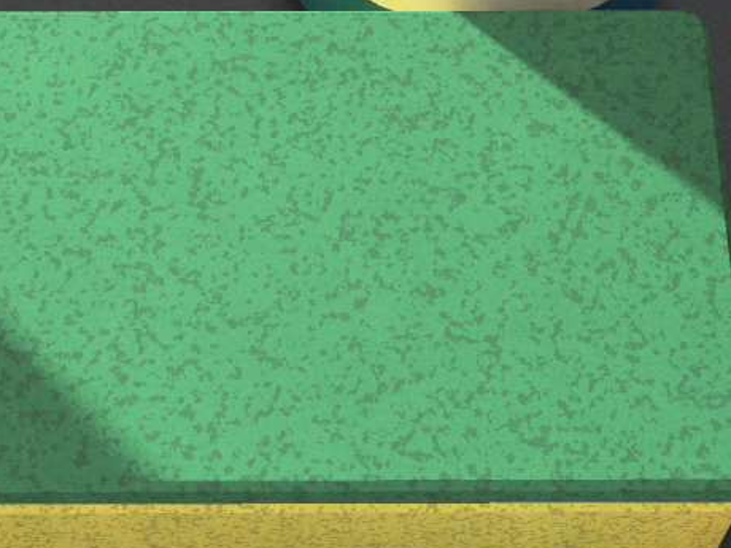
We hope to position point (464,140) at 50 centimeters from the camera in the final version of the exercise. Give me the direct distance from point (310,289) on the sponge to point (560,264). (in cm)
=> 3.1 centimeters.
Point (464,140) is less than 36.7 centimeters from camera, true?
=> Yep.
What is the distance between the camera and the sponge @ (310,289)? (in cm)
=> 22.8 centimeters.
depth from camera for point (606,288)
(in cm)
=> 22.9 centimeters.
